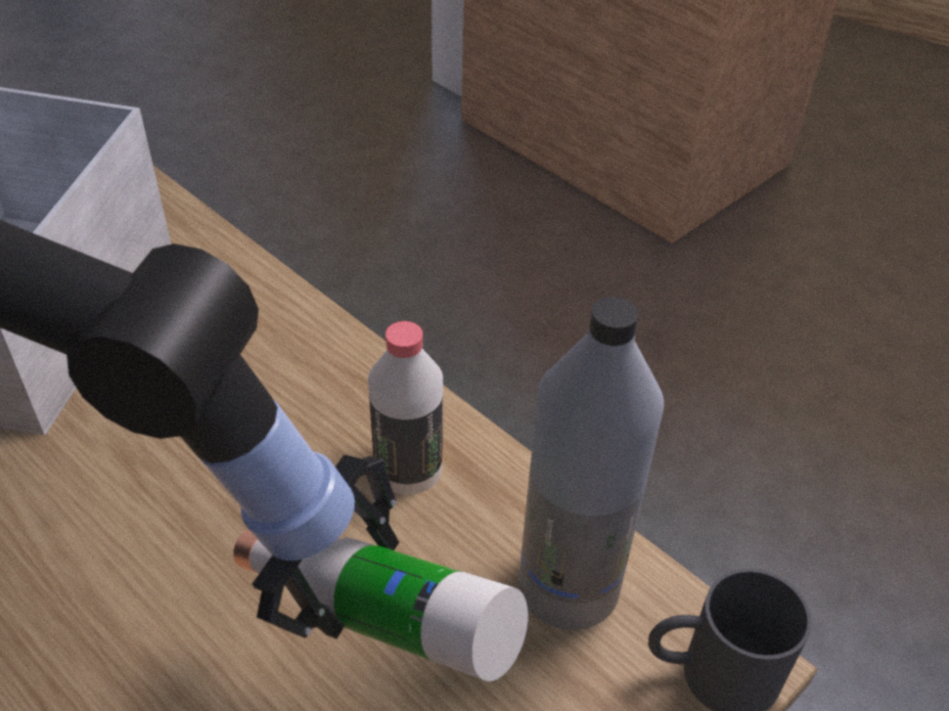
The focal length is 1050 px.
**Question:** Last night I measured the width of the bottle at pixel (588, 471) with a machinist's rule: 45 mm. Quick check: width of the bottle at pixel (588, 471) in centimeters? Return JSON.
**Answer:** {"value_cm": 4.5}

